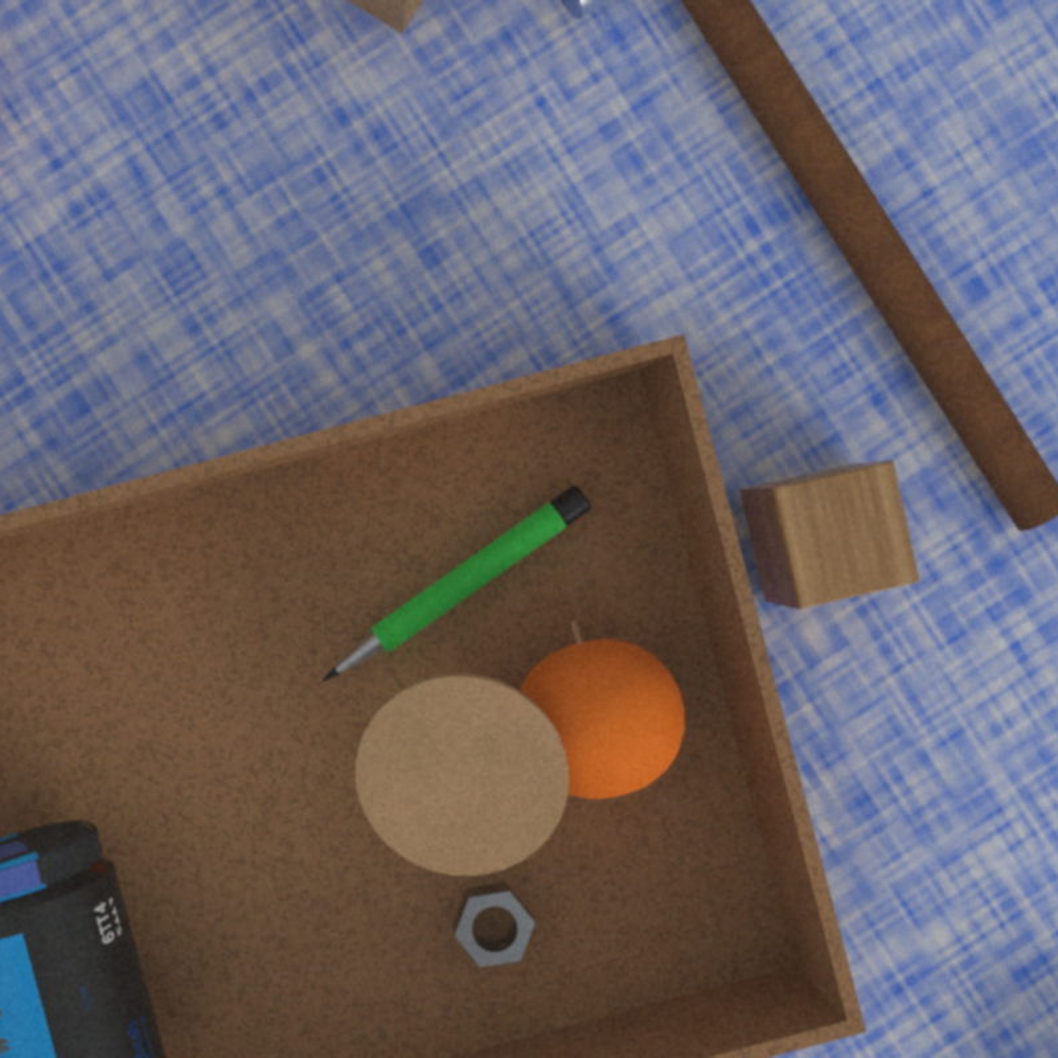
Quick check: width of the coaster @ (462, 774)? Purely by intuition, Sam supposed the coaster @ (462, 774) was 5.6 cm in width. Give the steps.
Distance ≈ 61.7 cm
Edges: (356, 774), (568, 774)
Span in pixels = 568 − 356 = 212 px
Focal length ≈ 1460 px
Actual span = distance × span in pixels ÷ focal length = 61.7 × 212 ÷ 1460 = 9.0 cm
